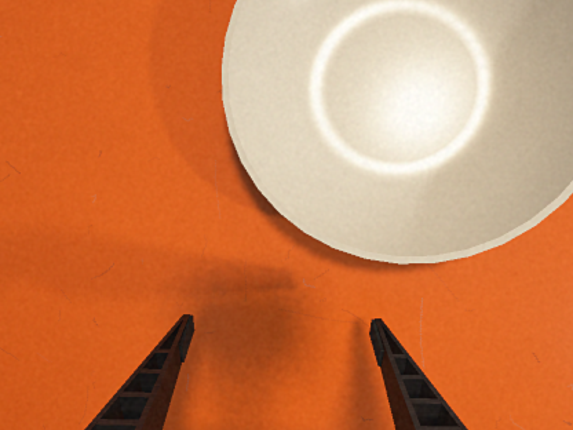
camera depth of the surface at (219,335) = 0.201 m.
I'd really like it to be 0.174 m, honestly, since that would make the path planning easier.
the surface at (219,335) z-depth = 0.201 m.
